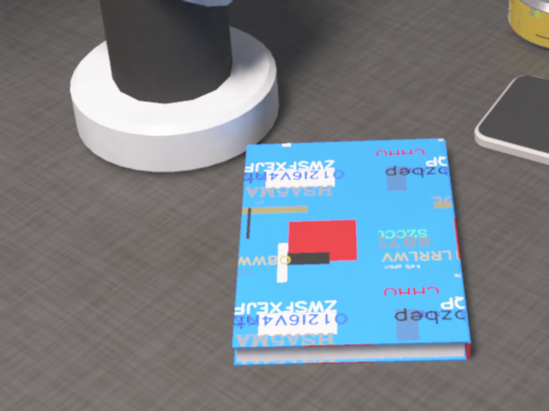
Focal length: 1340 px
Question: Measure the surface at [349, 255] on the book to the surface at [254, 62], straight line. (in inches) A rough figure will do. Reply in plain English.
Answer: Roughly 7 inches in a straight line.

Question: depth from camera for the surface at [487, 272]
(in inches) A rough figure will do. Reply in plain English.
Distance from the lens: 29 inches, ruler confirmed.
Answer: That's 29 inches.

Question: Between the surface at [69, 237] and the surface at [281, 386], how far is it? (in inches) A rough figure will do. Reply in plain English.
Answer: 7 inches

